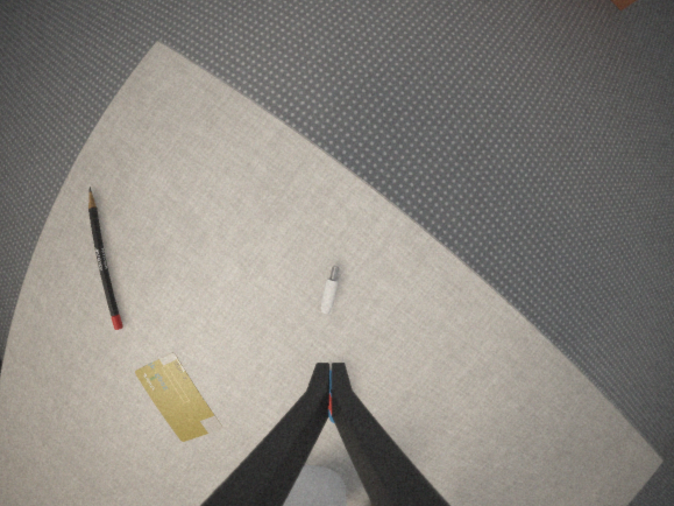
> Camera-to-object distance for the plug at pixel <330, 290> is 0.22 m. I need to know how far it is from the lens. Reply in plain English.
That's 0.22 m.
